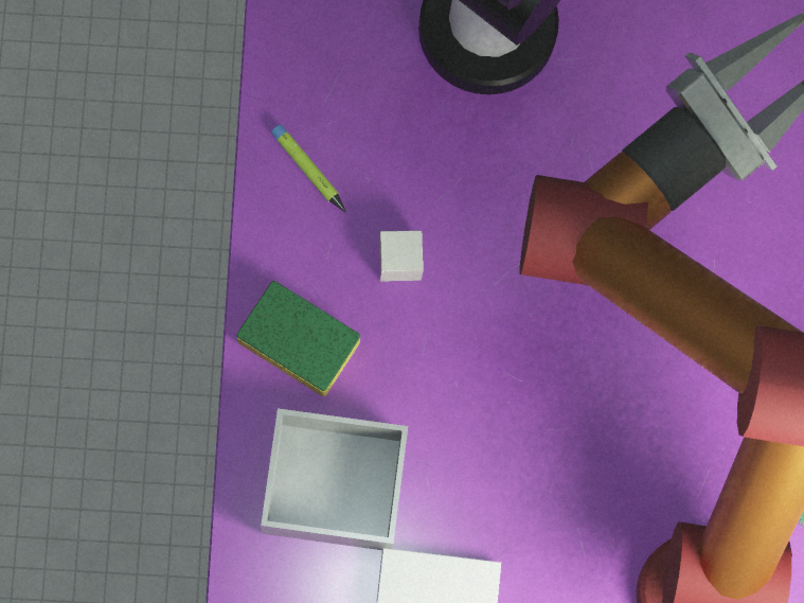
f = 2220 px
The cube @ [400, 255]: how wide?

roughly 0.04m

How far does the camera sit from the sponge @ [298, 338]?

Roughly 2.14m.

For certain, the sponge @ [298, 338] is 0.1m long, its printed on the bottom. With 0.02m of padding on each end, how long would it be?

That comes to 0.14m.

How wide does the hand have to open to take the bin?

0.12m

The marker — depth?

2.12m from the camera.

